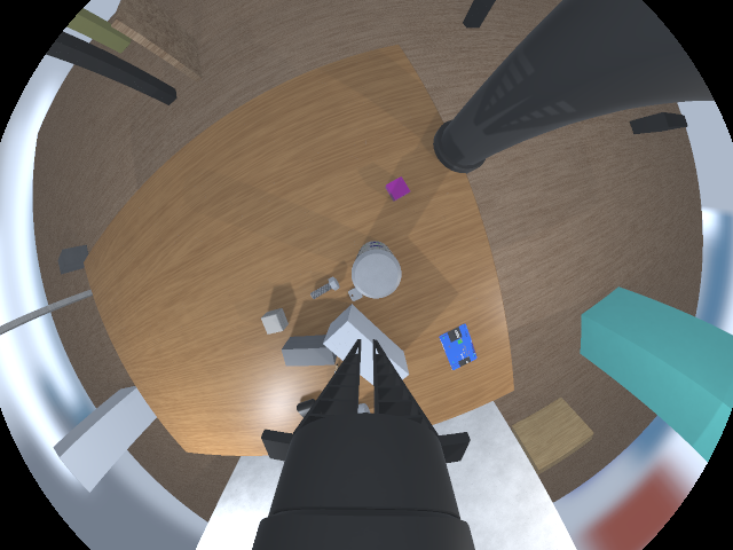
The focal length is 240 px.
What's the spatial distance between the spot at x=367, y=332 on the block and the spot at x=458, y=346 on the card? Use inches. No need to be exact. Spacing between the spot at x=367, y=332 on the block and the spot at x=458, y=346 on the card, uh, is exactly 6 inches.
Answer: 6 inches
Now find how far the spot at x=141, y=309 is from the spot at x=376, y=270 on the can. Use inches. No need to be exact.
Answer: 19 inches
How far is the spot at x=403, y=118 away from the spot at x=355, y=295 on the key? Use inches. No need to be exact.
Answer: 10 inches
